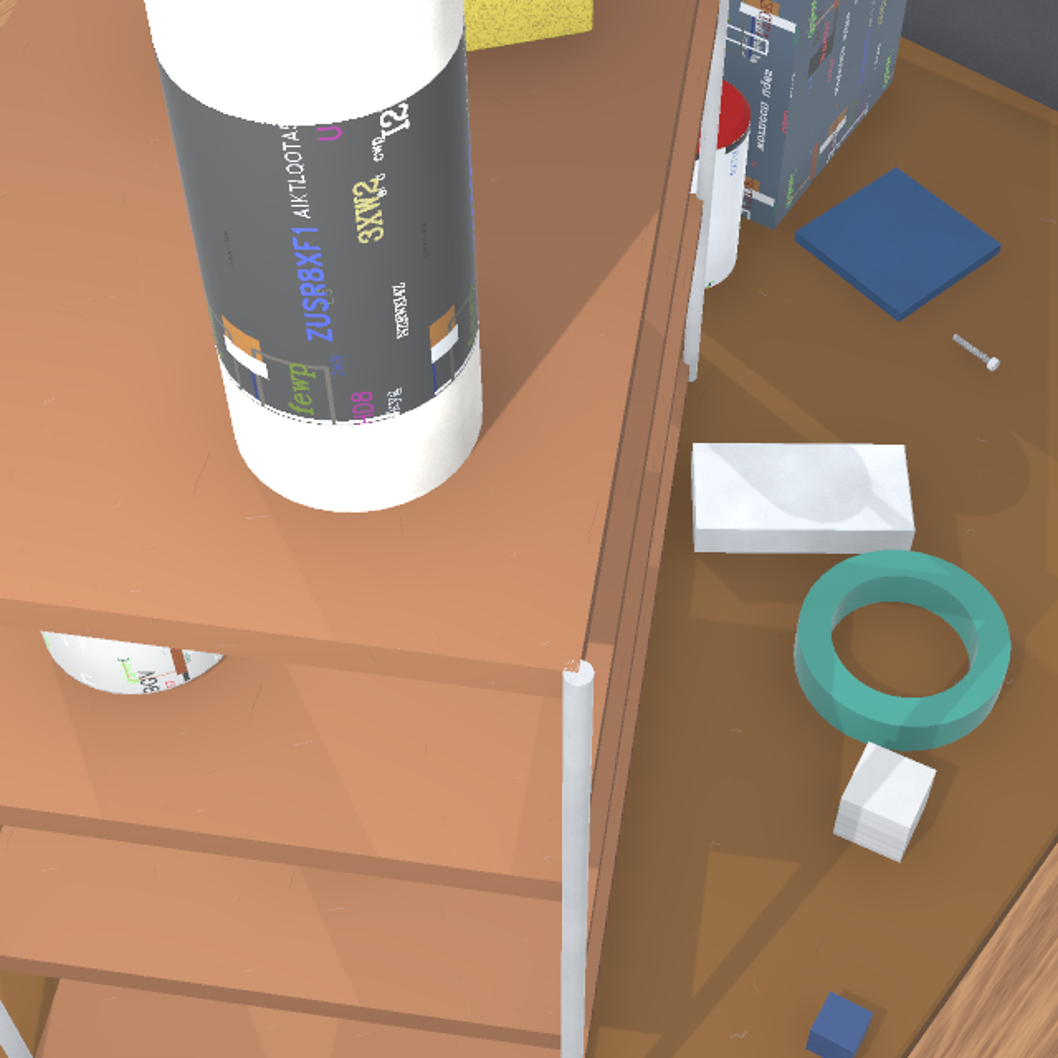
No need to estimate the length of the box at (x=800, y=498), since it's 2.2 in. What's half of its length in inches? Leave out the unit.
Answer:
1.1
